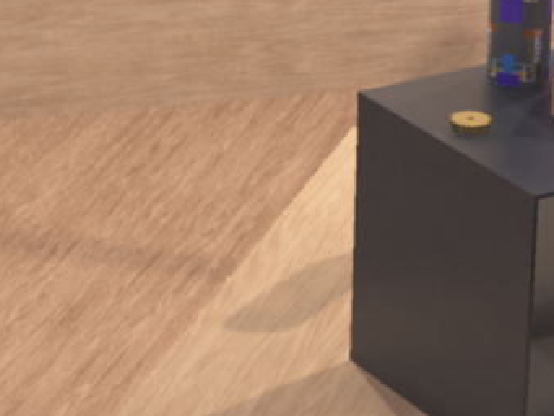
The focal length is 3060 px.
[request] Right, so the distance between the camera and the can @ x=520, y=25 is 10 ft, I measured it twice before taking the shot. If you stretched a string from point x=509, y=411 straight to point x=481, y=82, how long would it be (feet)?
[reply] Around 1.2 ft
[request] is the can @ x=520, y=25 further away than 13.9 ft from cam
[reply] No
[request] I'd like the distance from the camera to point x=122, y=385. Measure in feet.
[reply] Around 15.1 ft
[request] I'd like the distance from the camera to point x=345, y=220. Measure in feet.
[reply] Around 11.5 ft
